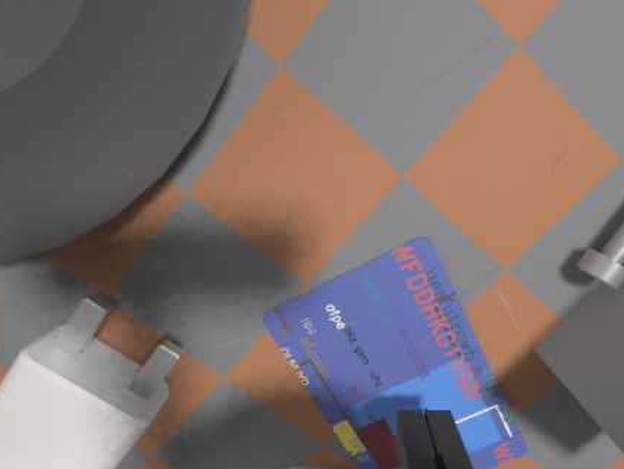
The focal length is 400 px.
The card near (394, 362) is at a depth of 11.9 centimetres.
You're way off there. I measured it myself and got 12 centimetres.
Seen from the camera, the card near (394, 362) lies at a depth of 12 centimetres.
